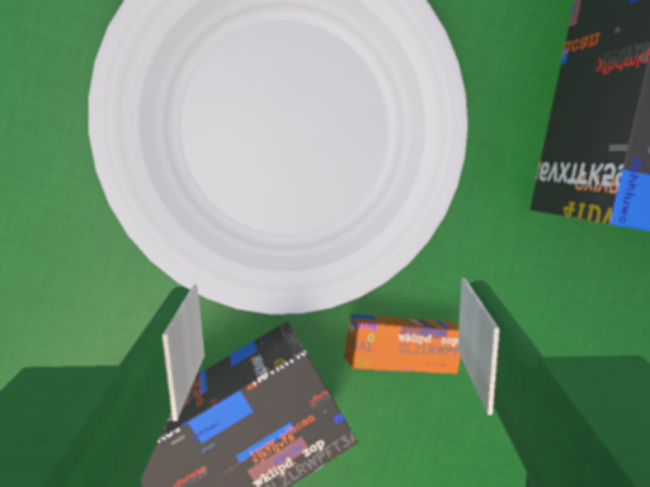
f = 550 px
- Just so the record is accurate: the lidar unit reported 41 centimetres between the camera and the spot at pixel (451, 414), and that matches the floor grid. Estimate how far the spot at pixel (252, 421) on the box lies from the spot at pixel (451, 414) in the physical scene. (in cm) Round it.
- 17 centimetres.
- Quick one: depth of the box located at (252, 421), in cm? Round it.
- 31 centimetres.
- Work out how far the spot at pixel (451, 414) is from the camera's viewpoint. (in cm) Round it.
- 41 centimetres.
